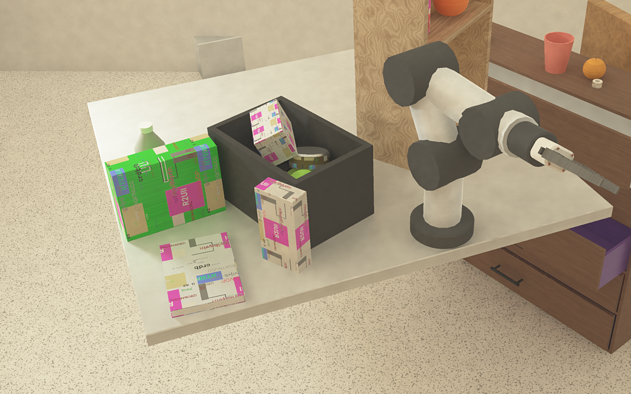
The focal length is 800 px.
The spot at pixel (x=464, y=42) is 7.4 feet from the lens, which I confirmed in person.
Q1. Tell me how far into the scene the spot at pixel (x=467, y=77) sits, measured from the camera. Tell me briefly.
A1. The depth of the spot at pixel (x=467, y=77) is 7.6 feet.

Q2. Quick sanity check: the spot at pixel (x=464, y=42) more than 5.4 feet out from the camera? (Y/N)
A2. Y

